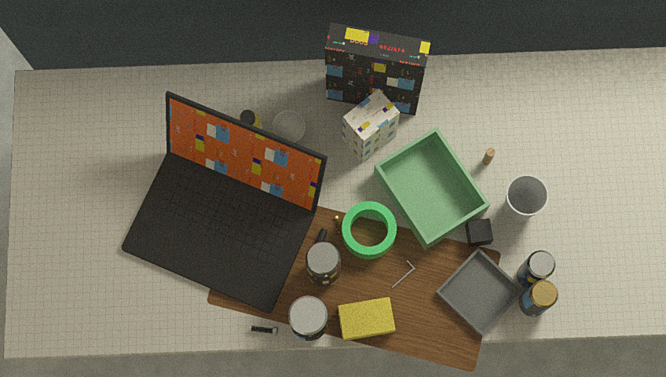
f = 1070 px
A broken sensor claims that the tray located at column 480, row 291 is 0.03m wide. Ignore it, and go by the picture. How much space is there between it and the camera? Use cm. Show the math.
Physical size ≈ 12.4 cm
Opposite edges: (457, 270), (503, 313)
Size in the image = √((503 − 457)² + (313 − 270)²) = 63 px
Depth = focal length × physical size ÷ size in the image = 1070 × 12.4 ÷ 63 = 210.6 cm
